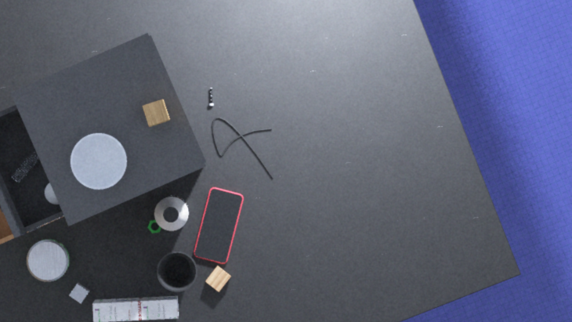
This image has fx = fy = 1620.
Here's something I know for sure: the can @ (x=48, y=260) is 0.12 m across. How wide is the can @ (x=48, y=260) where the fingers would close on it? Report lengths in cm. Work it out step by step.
Physical span ≈ 12.0 cm (as stated)
No estimate is needed, so the answer is 12.0 cm.
